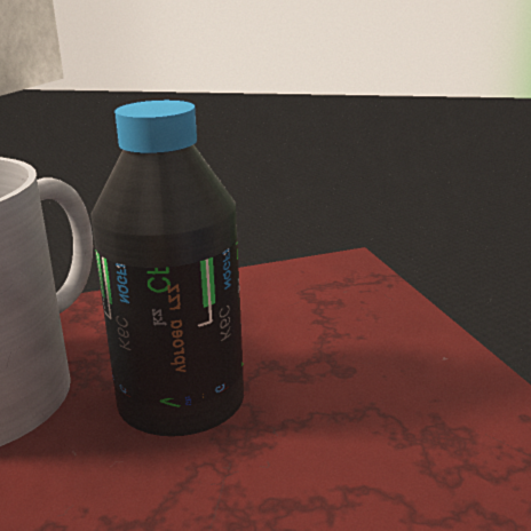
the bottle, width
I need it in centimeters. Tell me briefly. 5.4 centimeters
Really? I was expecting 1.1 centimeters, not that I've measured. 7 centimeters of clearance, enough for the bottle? yes
